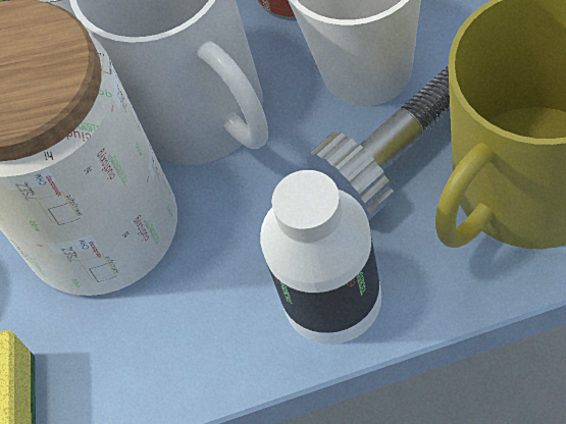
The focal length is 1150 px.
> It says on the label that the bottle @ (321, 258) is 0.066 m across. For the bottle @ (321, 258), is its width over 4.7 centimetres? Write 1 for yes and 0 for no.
1
